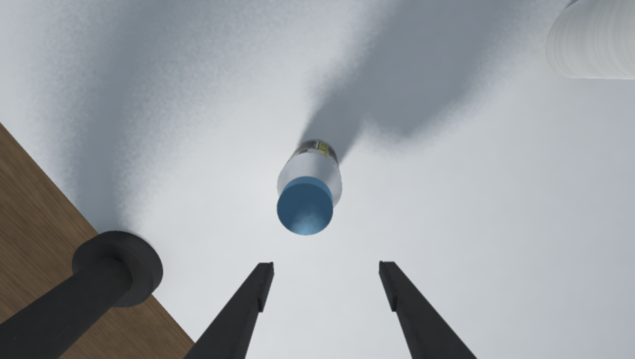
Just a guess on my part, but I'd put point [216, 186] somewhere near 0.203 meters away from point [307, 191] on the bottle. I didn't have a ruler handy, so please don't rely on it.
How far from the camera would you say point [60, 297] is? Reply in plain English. It's roughly 0.207 meters from the lens.
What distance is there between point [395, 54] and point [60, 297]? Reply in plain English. roughly 0.353 meters
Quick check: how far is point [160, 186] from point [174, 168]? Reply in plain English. They're about 0.026 meters apart.
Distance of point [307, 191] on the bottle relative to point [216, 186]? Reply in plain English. I get 0.162 meters.
